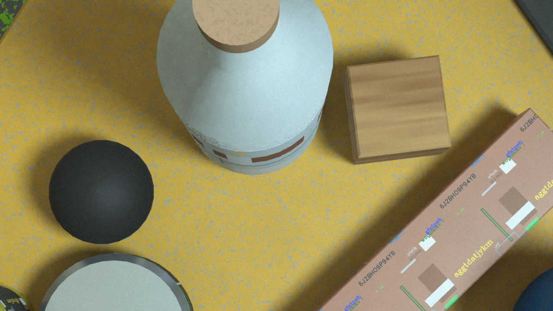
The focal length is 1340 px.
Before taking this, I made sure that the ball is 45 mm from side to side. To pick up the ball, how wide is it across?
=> 45 mm.
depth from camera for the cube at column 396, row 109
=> Around 575 mm.
